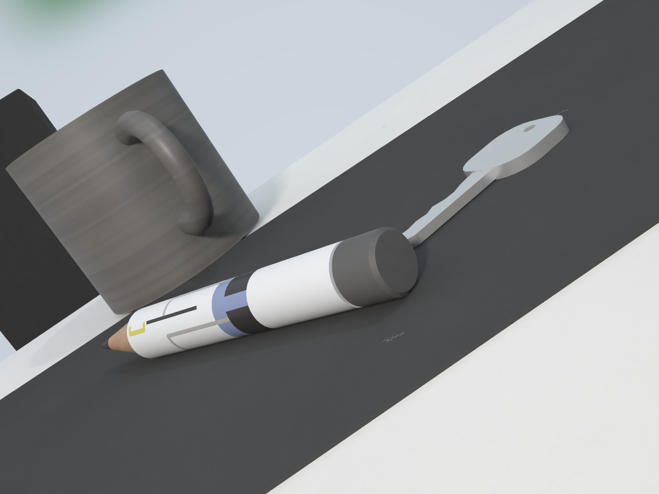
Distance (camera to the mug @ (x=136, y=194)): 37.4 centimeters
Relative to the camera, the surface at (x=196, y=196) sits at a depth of 34.4 centimeters.
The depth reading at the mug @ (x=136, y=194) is 37.4 centimeters.
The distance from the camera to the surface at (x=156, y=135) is 33.7 centimeters.
